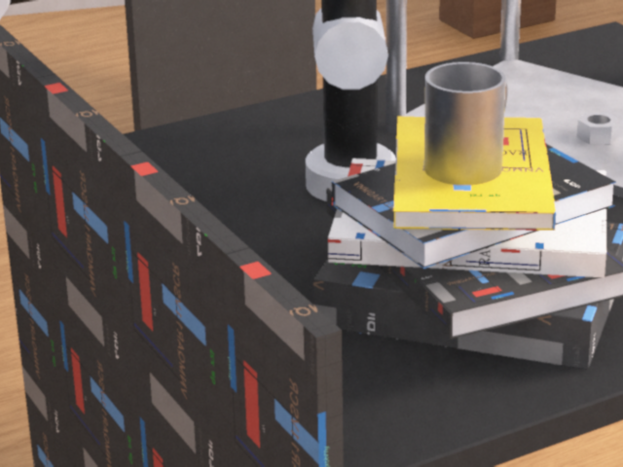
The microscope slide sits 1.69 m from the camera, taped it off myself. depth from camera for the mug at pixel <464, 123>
1.35 m

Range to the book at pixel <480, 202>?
1.35 m

